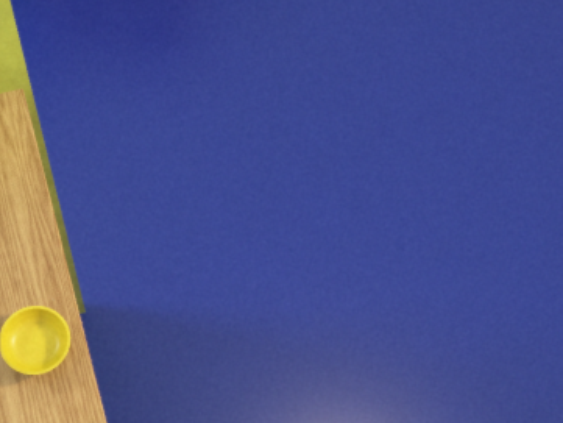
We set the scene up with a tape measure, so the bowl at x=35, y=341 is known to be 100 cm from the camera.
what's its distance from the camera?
100 cm
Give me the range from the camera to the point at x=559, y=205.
around 215.9 cm
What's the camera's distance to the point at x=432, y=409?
around 193.4 cm
